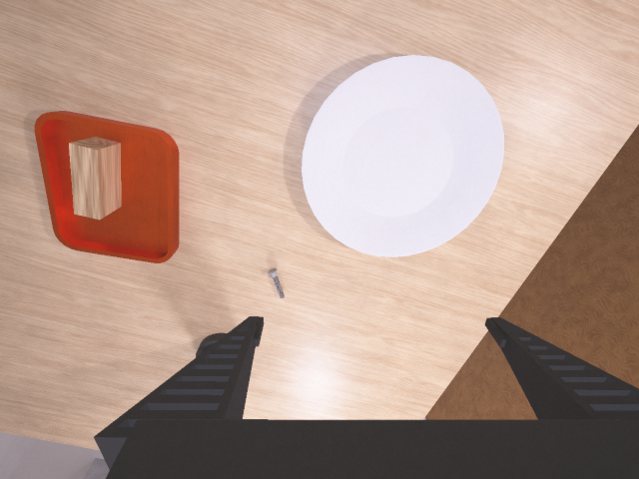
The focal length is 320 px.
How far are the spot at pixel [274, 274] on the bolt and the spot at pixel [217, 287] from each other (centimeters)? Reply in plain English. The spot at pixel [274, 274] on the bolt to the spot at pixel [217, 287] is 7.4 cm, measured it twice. Straight-line distance, the spot at pixel [274, 274] on the bolt to the spot at pixel [217, 287]: 7.4 cm.
